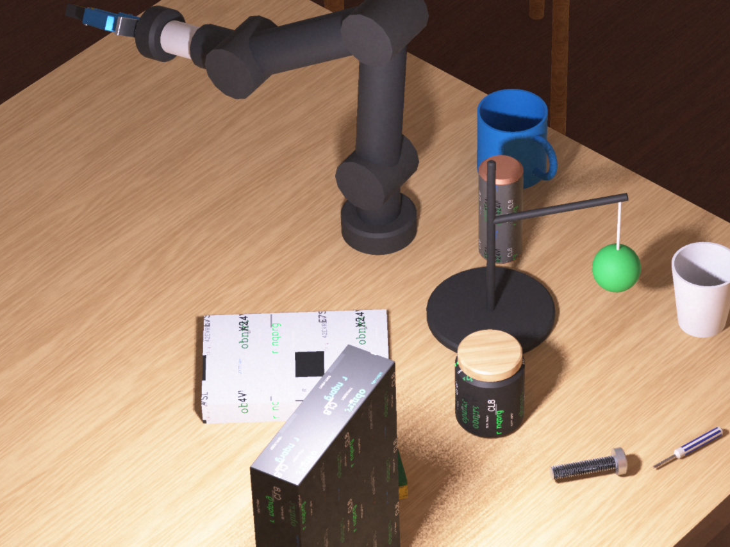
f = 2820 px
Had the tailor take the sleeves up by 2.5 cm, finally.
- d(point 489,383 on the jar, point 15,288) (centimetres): 63
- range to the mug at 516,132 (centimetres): 344
